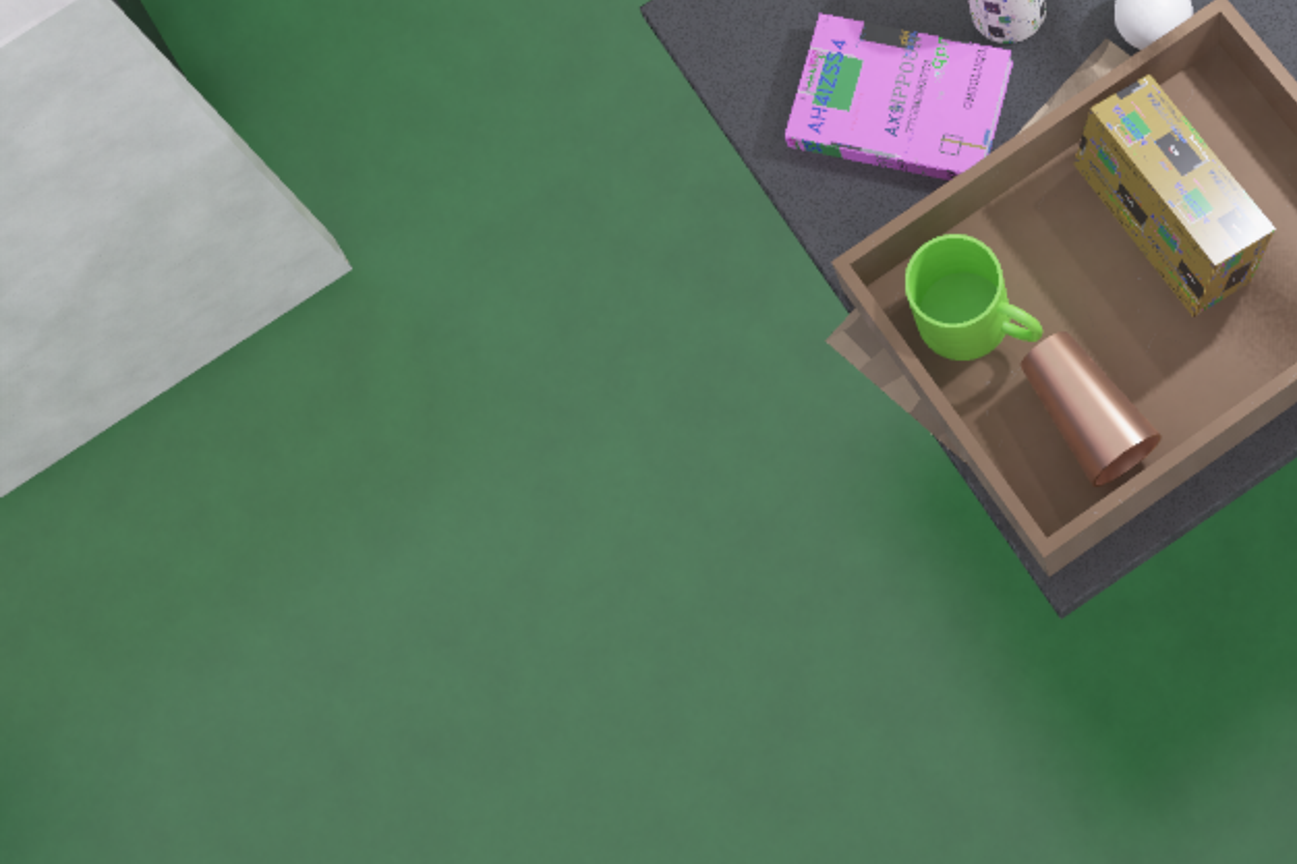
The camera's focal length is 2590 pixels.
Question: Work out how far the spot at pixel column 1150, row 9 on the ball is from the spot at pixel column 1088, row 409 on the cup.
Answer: Roughly 0.35m

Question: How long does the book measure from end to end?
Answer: Roughly 0.17m

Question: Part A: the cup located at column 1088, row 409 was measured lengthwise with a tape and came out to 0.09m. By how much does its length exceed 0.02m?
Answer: 0.07m

